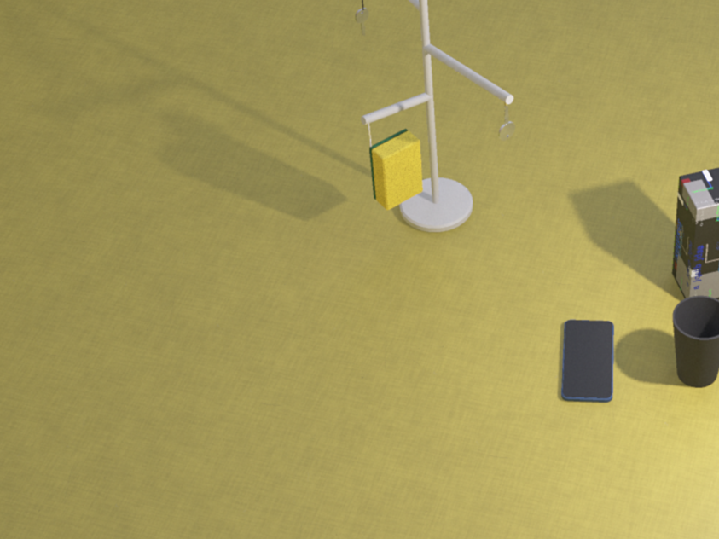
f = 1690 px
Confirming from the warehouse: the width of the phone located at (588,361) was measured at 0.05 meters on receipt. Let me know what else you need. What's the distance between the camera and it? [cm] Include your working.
True span ≈ 5.0 cm (your figure)
Edges: (563, 360), (613, 361)
Span in pixels = √((613 − 563)² + (361 − 360)²) = 50 px
Depth = focal length × true span ÷ span in pixels = 1690 × 5.0 ÷ 50 = 169.0 cm
